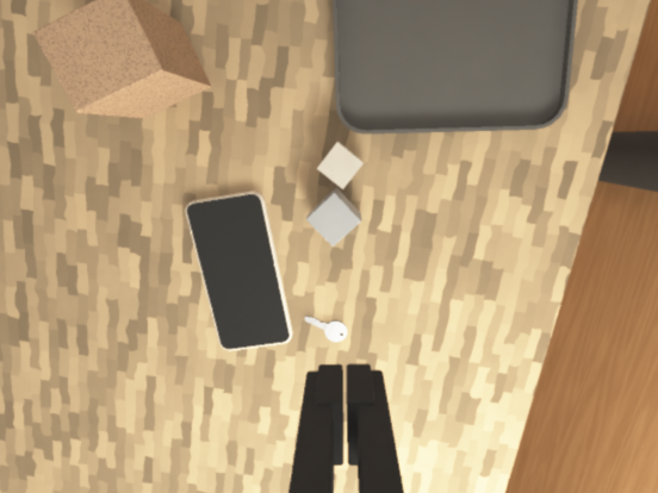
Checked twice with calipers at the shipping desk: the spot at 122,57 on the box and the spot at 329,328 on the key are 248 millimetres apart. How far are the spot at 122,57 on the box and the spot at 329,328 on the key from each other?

248 millimetres.

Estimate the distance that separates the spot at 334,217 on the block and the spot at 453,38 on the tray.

157 millimetres.

